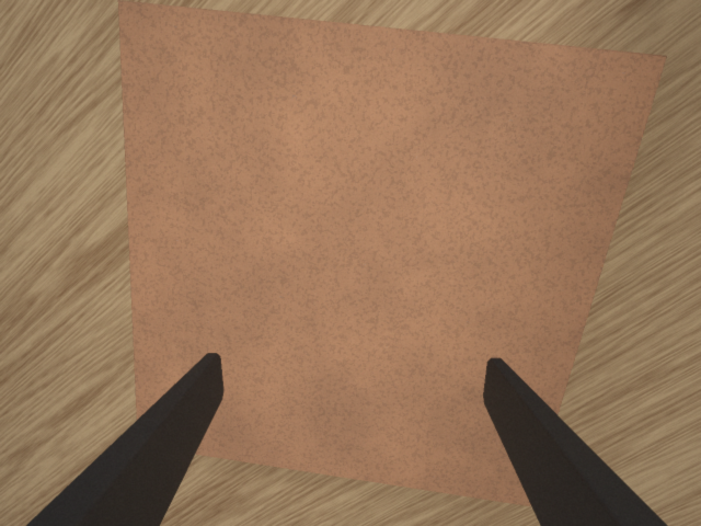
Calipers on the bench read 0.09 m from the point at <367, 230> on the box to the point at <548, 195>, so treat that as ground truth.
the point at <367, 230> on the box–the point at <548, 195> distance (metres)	0.09
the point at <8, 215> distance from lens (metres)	0.232
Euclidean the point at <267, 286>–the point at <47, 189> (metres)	0.152
